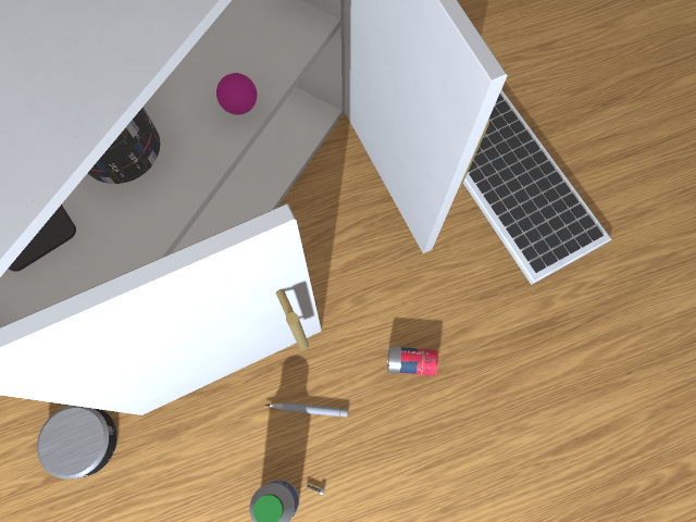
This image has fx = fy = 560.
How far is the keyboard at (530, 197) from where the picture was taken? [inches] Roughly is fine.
Roughly 31 inches
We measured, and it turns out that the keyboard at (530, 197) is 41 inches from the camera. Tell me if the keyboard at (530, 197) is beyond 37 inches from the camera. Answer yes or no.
Yes
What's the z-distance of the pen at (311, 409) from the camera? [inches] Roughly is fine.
Roughly 37 inches
